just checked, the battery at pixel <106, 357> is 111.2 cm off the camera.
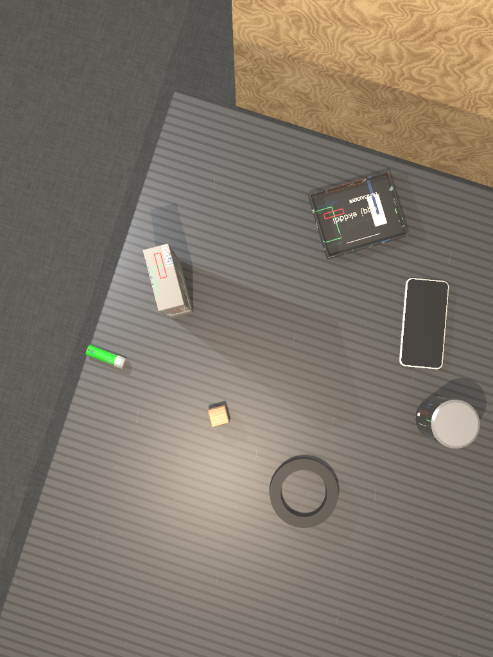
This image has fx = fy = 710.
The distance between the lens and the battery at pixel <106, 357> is 111.2 cm.
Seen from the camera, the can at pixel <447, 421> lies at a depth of 102.1 cm.
